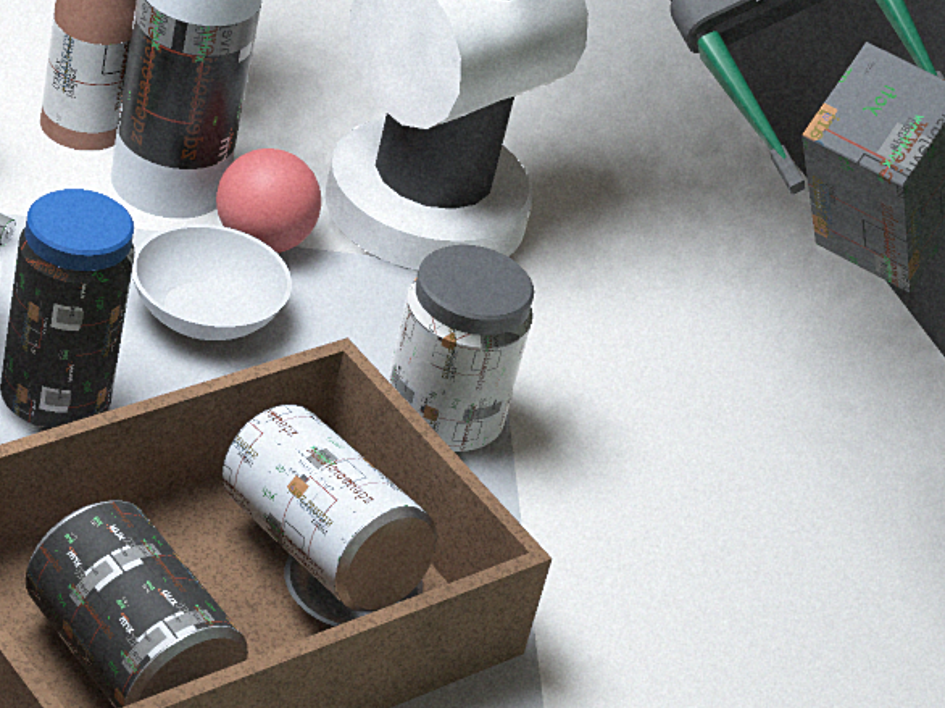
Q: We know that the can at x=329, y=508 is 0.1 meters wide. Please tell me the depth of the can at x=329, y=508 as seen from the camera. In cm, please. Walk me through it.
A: Real size: about 10.0 cm (given)
Opposite edges: (288, 551), (369, 463)
Size in pixels = sqrt((369 - 288)^2 + (551 - 463)^2) = 120 px
Focal length: about 2840 px
Distance from the camera = focal length * real size / size in pixels = 2840 * 10.0 / 120 = 236.7 cm
